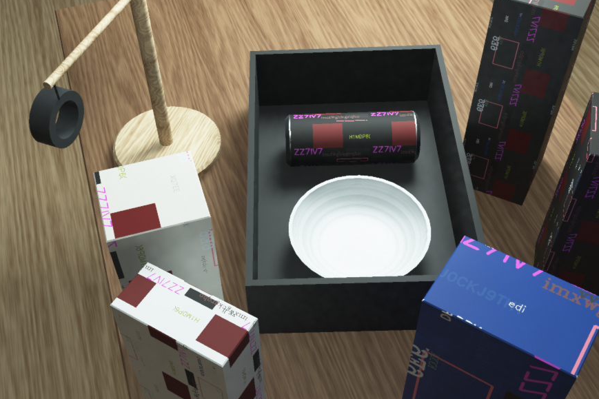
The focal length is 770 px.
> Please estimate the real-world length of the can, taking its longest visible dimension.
13.3 cm
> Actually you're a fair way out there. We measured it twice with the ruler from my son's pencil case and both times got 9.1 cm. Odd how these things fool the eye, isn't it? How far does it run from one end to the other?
9.1 cm
